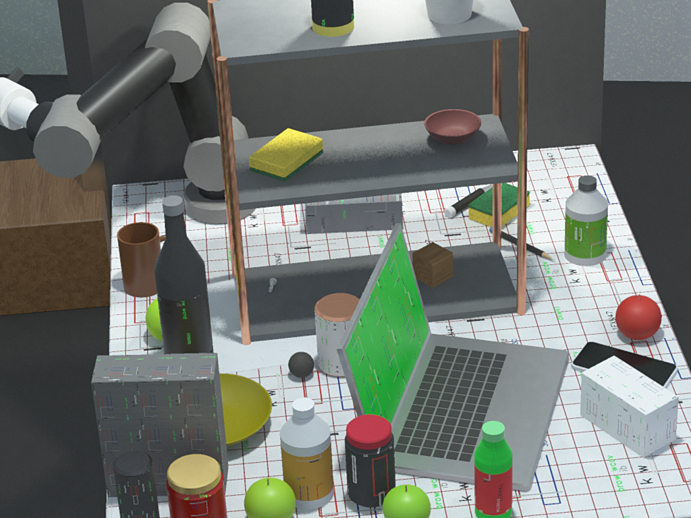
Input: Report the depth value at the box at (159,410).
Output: 2.58 m or so.
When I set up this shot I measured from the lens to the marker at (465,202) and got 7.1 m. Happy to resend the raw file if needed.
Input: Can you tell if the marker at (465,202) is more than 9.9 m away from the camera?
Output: no
